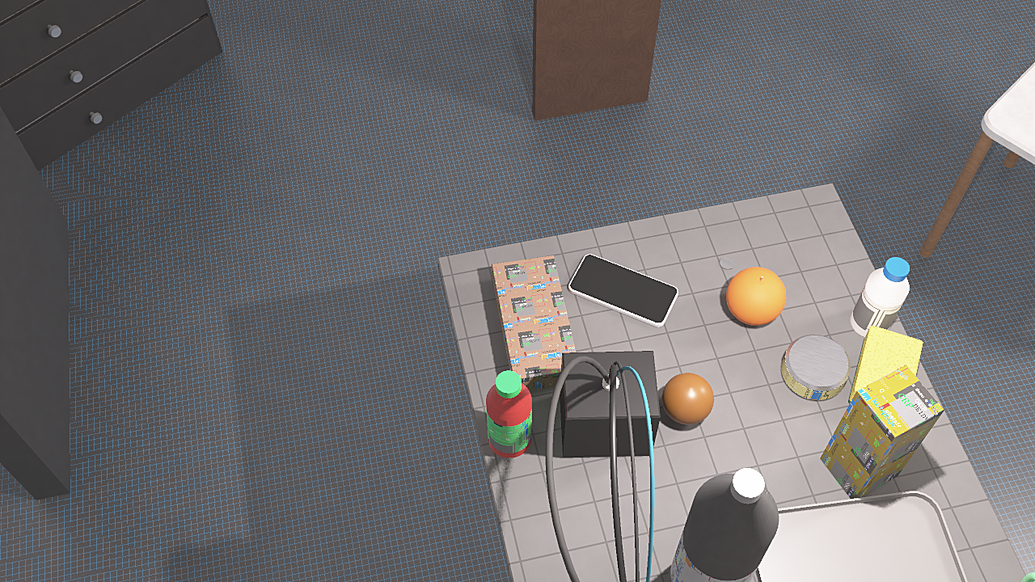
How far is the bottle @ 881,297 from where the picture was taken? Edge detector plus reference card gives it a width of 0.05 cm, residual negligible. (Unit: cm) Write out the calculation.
0.05 cm can't be right, so I'll go by the picture.
Physical span ≈ 5.2 cm
Opposite edges: (863, 288), (900, 306)
Span in pixels = √((900 − 863)² + (306 − 288)²) = 41 px
Focal length ≈ 1100 px
Depth = focal length × physical span / span in pixels = 1100 × 5.2 / 41 = 139.5 cm
